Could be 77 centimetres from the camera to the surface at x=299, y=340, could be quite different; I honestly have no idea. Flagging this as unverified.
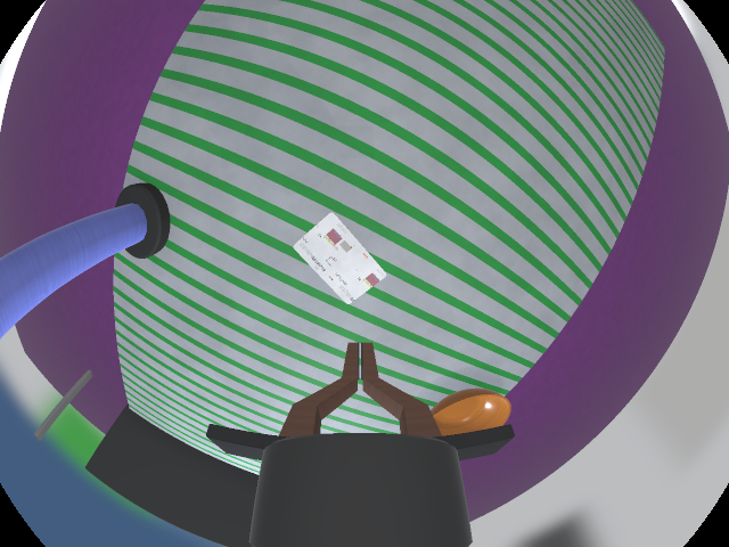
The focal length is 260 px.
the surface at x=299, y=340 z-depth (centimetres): 29.7
